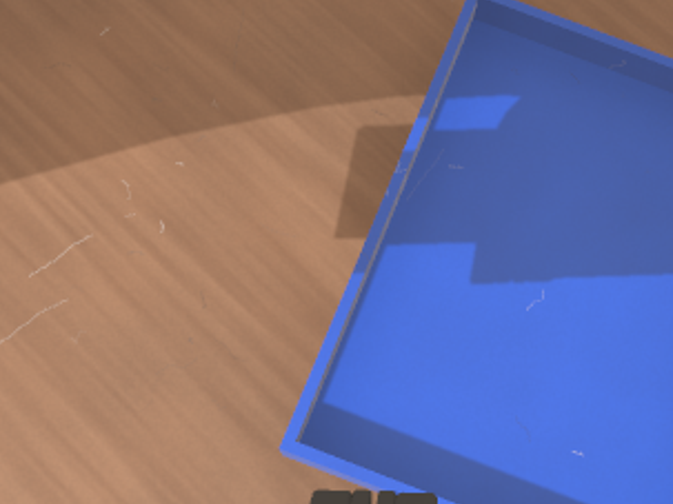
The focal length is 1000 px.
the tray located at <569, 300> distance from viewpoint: 21 cm
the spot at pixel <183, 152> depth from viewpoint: 22.3 cm
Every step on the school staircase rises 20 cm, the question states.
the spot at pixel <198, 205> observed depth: 21.9 cm
